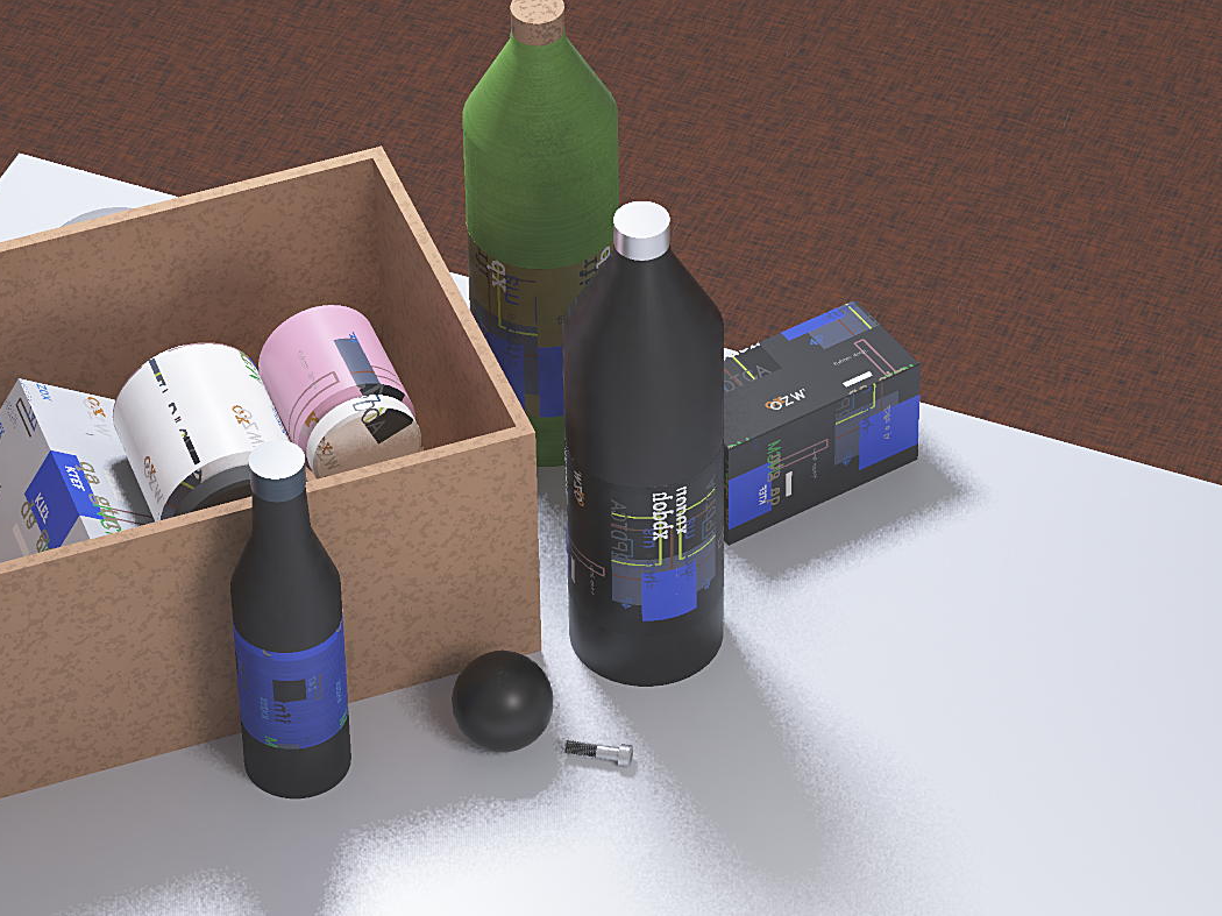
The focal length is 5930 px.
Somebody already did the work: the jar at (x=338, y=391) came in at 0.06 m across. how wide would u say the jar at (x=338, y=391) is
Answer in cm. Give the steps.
True span: about 6.0 cm (given)
No estimate is needed, so the answer is 6.0 cm.
